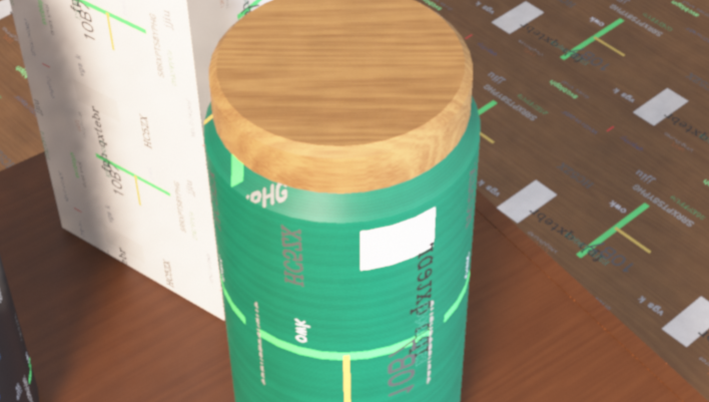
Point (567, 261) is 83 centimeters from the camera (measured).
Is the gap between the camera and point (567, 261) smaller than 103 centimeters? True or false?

True

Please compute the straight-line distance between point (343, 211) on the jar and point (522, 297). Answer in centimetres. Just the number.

12

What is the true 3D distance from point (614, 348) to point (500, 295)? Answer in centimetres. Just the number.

3.2

